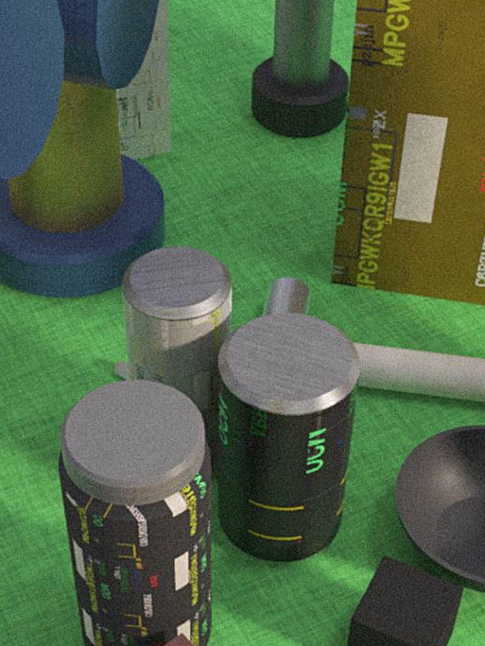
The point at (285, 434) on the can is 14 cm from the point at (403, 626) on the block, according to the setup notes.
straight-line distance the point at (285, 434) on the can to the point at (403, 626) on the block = 14 cm
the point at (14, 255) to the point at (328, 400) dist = 39 cm
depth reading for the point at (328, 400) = 73 cm
